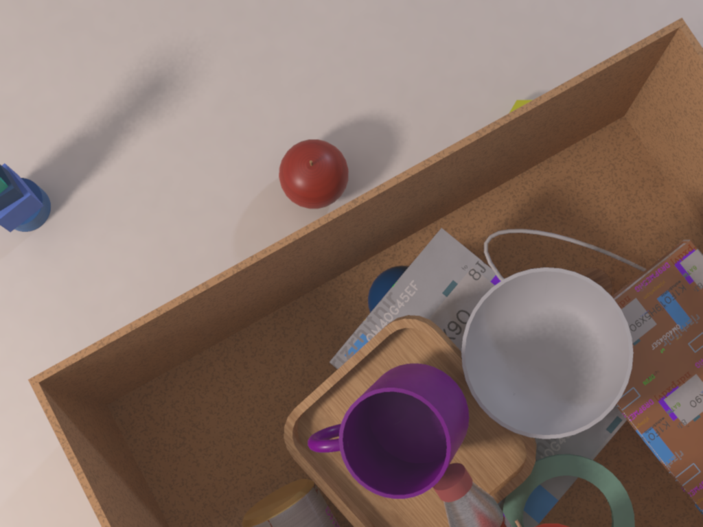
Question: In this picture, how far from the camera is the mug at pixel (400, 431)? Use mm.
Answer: ~927 mm

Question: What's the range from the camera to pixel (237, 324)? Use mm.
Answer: ~1062 mm

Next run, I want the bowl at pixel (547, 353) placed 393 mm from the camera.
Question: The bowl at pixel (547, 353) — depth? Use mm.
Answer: ~932 mm

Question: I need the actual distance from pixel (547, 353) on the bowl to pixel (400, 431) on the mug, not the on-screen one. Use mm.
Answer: ~139 mm

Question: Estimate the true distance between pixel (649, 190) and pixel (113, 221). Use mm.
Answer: ~535 mm

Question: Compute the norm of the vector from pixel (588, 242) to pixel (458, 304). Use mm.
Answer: ~174 mm

